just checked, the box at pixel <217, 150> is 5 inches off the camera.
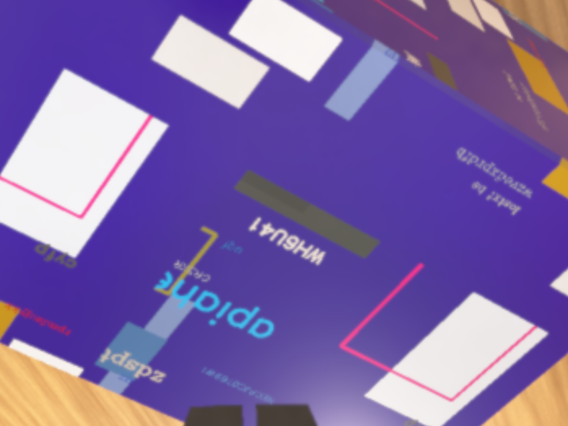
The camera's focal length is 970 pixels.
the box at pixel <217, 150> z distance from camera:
5 inches
